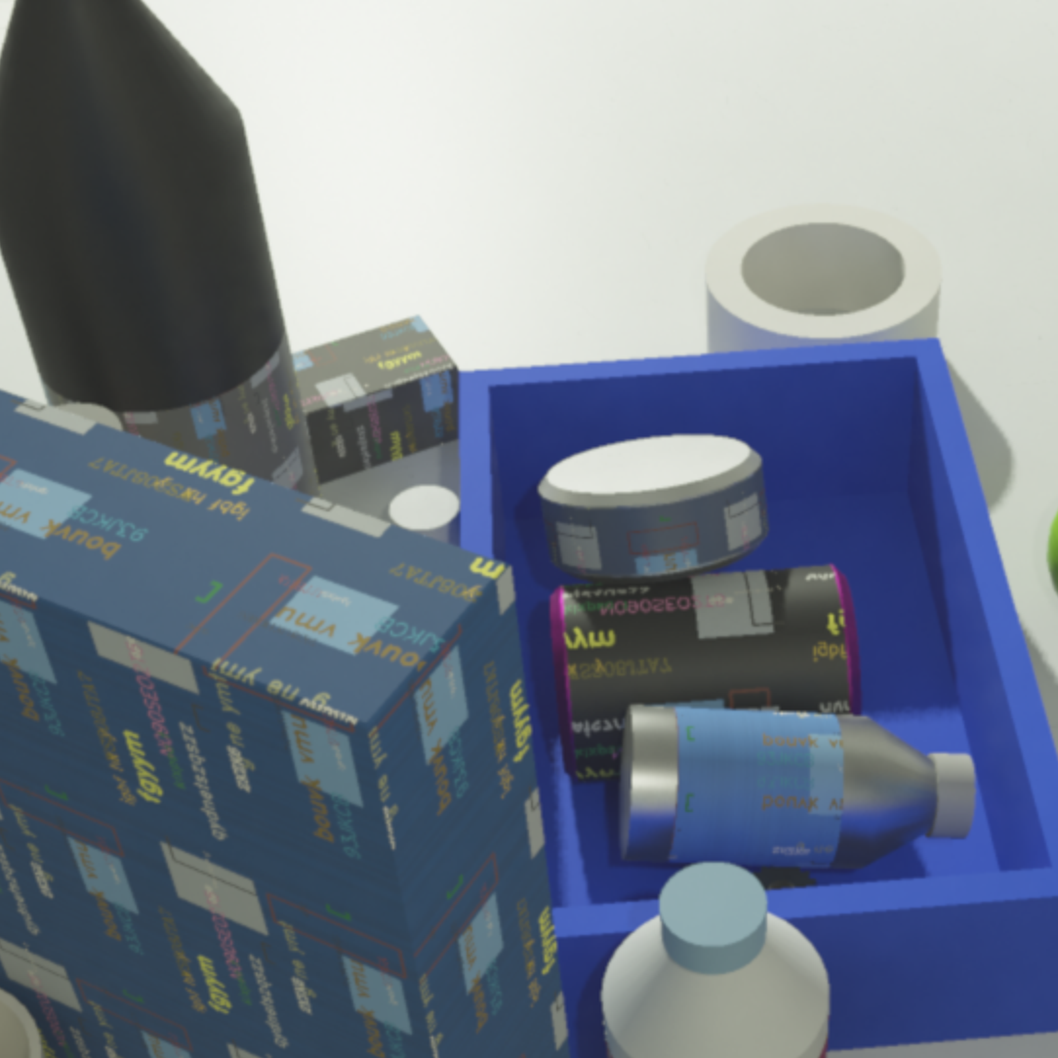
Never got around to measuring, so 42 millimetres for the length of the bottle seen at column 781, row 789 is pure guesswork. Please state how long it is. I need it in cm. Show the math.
Depth ≈ 69.4 cm
Opposite edges: (622, 782), (975, 796)
Size in the image = √((975 − 622)² + (796 − 782)²) = 353 px
Focal length ≈ 2040 px
True size = depth × size in the image / focal length = 69.4 × 353 / 2040 = 12.0 cm
